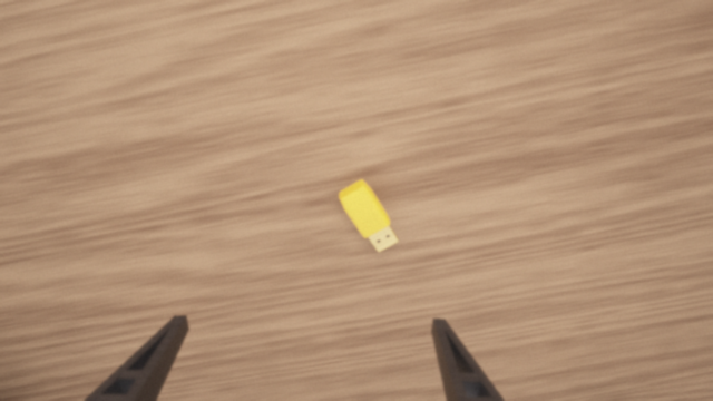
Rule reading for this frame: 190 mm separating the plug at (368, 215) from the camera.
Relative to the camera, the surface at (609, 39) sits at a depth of 172 mm.
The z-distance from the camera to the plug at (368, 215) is 190 mm.
